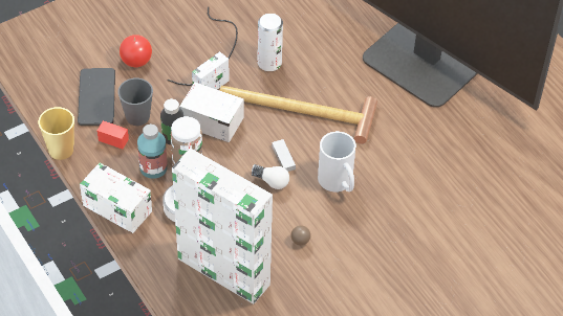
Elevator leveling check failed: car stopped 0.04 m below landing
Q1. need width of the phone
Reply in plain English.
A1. The true width of the phone is 0.07 m.

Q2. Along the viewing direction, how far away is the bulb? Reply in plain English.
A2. The range from the camera to the bulb is 2.97 m.

